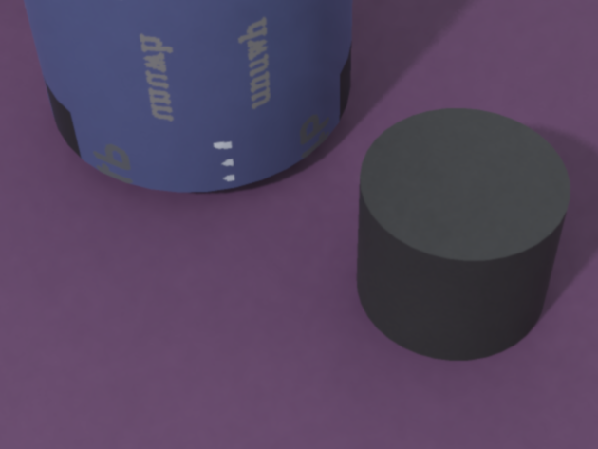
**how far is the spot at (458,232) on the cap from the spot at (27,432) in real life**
88 millimeters

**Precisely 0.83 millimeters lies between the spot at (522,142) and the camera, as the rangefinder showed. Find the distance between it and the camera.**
I think there's been a mix-up: it looks like 210 millimeters, not 0.83 millimeters.

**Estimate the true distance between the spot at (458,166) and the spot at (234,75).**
46 millimeters

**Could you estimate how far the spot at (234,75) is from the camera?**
214 millimeters

